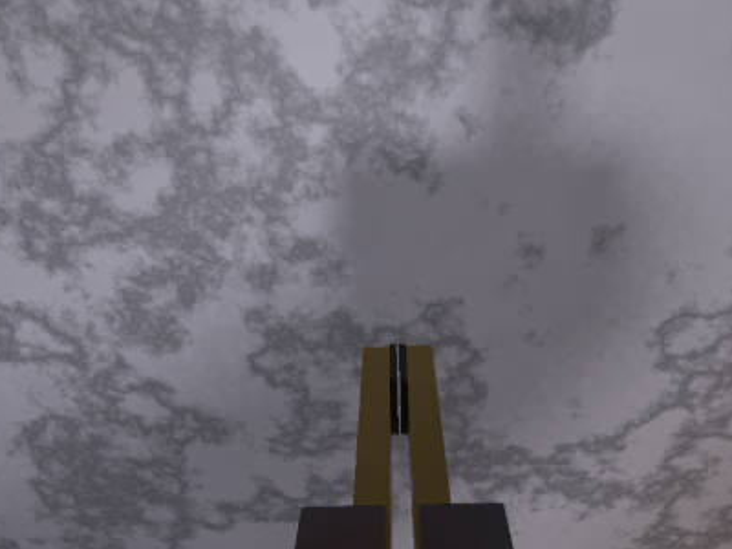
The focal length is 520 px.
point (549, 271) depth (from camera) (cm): 28.1
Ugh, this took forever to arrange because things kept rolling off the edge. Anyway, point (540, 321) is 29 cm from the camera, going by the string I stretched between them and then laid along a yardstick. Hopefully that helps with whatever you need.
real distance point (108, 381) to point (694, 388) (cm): 35.5
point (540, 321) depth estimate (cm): 29
